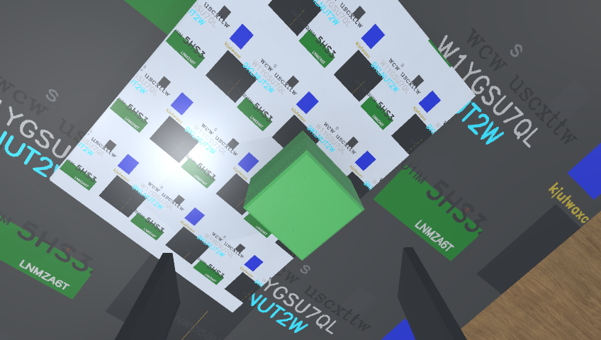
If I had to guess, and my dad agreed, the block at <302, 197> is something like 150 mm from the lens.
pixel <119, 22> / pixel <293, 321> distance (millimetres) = 231
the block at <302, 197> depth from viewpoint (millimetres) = 176
